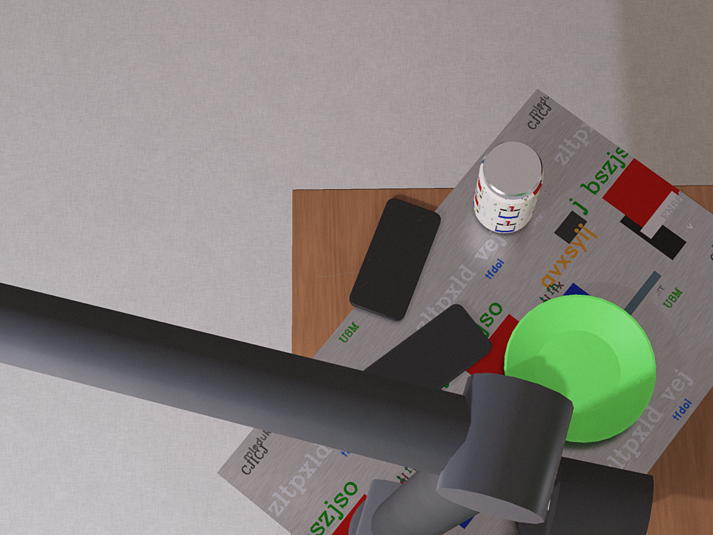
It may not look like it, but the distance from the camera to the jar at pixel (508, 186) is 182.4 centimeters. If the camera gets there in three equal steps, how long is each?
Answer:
60.8 centimeters.
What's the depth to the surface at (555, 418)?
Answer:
Approximately 113.4 centimeters.
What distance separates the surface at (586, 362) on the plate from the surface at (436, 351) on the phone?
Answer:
Approximately 18.6 centimeters.
